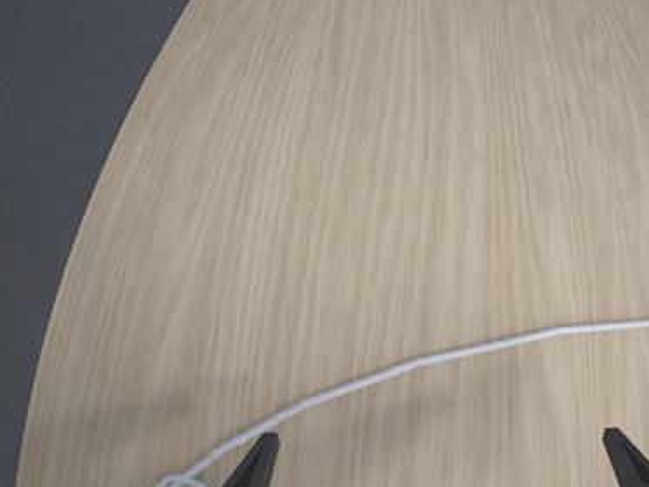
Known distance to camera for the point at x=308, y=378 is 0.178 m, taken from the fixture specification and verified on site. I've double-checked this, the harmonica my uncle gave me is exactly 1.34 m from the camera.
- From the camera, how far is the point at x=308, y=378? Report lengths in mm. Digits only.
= 178
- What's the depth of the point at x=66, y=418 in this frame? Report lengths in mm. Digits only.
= 178
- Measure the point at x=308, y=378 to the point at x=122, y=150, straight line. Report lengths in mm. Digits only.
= 150
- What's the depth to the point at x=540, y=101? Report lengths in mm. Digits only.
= 237
